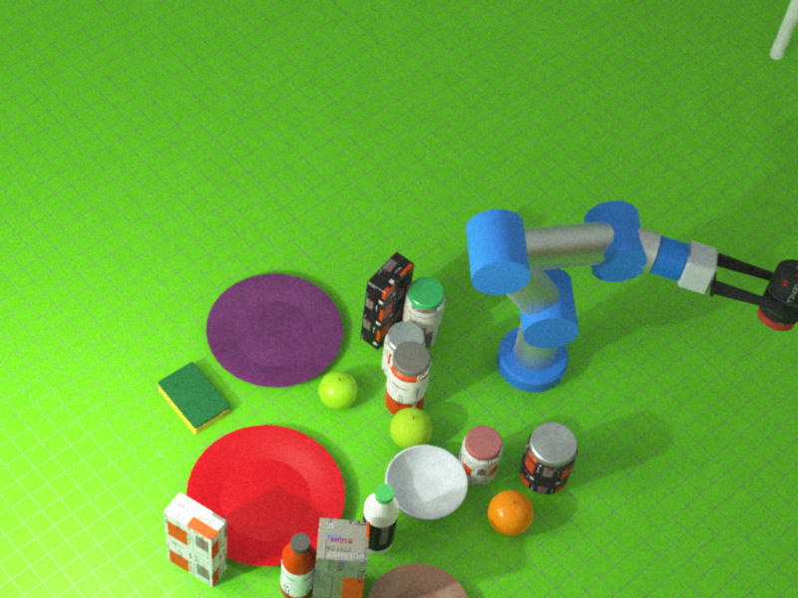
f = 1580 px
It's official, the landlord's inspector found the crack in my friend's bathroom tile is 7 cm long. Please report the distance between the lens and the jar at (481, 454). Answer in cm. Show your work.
Physical span ≈ 6.5 cm
Endpoints: (461, 450), (499, 460)
Apparent span = √((499 − 461)² + (460 − 450)²) = 39 px
Depth = focal length × physical span ÷ apparent span = 1580 × 6.5 ÷ 39 = 263.3 cm
